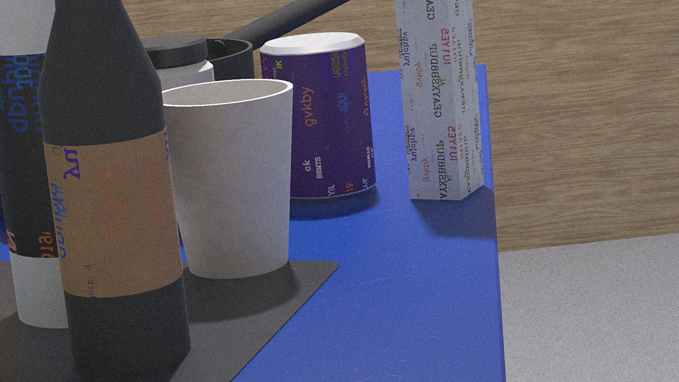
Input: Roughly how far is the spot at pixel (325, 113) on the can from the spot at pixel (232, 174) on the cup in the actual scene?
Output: about 18.2 cm
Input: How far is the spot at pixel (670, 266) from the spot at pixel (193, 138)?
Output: about 272 cm
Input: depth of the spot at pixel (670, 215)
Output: about 366.1 cm
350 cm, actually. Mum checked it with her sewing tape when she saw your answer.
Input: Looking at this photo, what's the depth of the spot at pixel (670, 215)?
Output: 350 cm
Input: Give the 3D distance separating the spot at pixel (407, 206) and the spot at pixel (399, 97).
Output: about 40.1 cm
